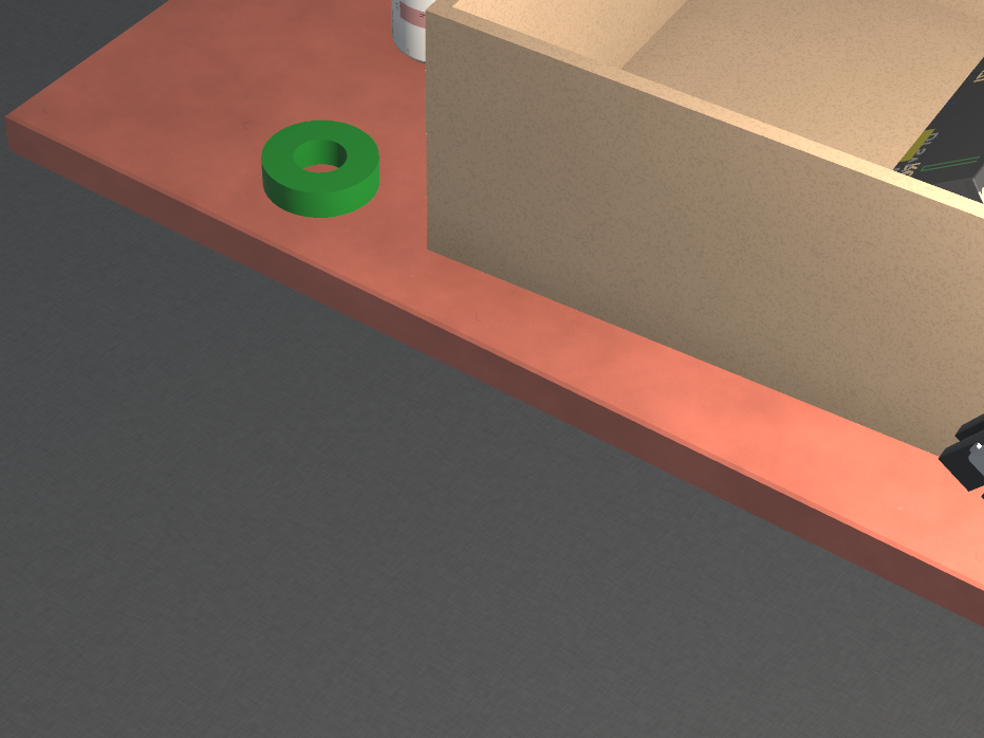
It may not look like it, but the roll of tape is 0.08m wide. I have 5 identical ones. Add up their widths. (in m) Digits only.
0.4
